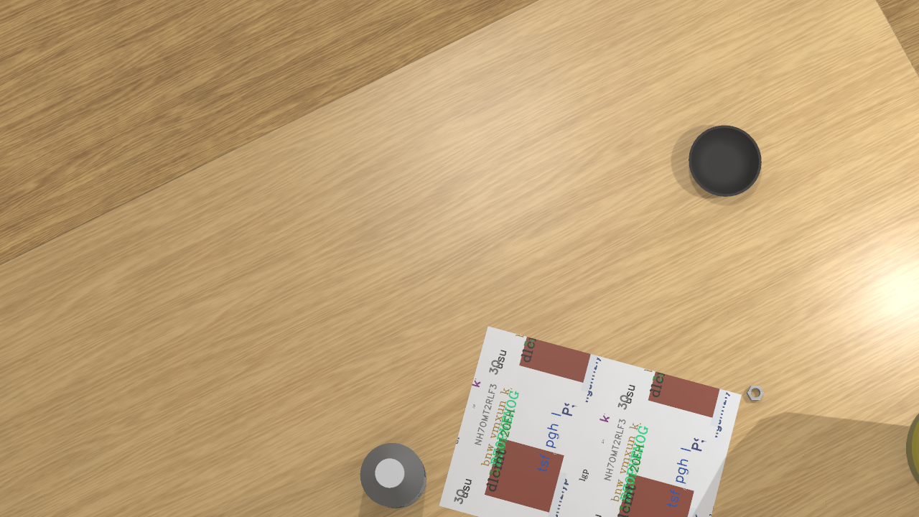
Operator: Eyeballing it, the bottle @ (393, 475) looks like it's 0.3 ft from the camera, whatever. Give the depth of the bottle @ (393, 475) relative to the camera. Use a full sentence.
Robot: The z-distance from the camera to the bottle @ (393, 475) is 6.1 ft.
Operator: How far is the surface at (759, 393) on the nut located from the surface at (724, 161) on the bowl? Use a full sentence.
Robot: Going straight from the surface at (759, 393) on the nut to the surface at (724, 161) on the bowl covers 0.9 ft.
